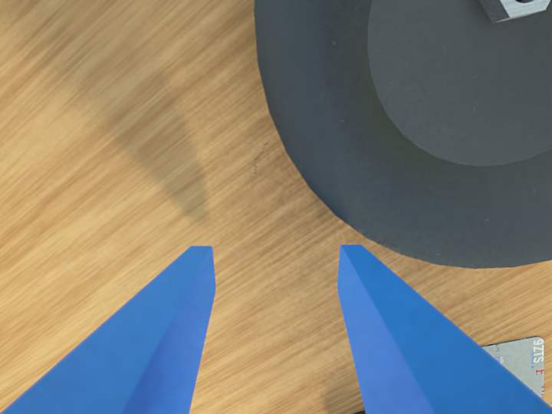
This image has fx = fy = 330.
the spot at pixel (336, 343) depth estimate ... 14.6 centimeters
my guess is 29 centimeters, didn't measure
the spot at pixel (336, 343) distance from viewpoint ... 14.6 centimeters
